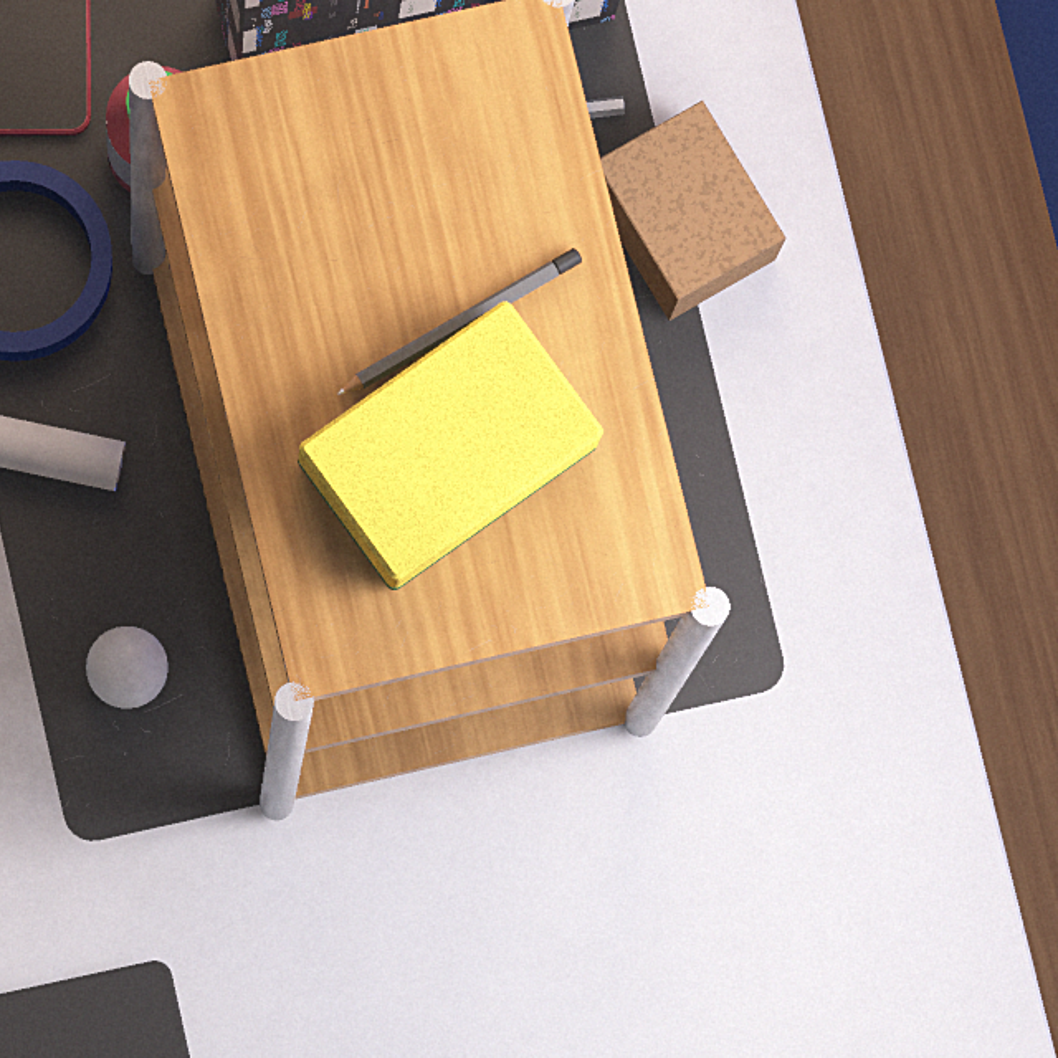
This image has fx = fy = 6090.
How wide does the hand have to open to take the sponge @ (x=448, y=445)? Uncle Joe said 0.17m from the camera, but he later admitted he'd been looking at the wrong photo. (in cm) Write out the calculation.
Distance from the camera: about 257.6 cm
Edges: (398, 373), (500, 516)
Span in the image = sqrt((500 - 398)^2 + (516 - 373)^2) = 176 px
Physical span = distance from the camera * span in the image / focal length = 257.6 * 176 / 6090 = 7.4 cm
